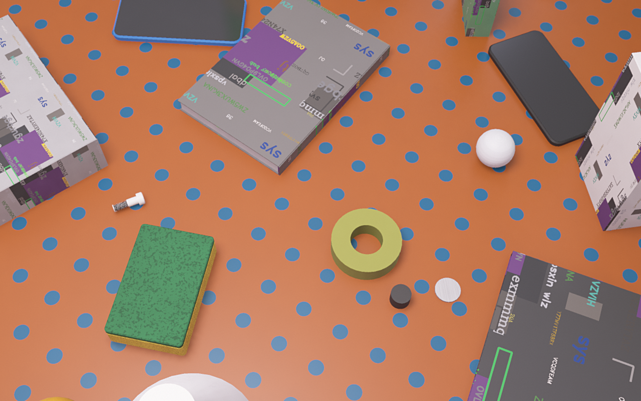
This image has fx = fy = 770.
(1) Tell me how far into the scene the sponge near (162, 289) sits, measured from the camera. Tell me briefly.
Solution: I'd say 0.714 m.
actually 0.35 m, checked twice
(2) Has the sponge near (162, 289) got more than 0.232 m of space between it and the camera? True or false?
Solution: true
